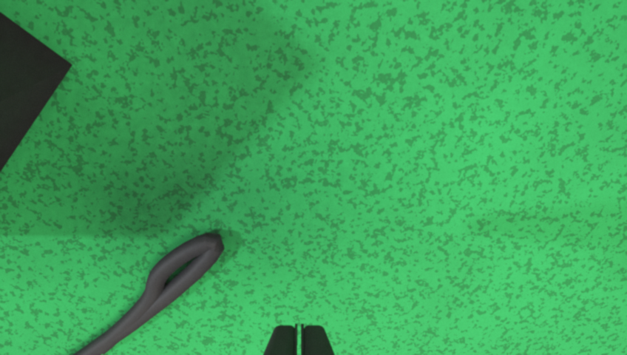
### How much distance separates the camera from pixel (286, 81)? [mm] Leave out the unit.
117

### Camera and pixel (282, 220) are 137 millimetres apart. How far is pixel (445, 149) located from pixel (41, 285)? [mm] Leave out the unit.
138

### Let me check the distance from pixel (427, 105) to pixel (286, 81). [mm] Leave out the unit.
40

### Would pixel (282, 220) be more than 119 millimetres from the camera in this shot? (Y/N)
Y.

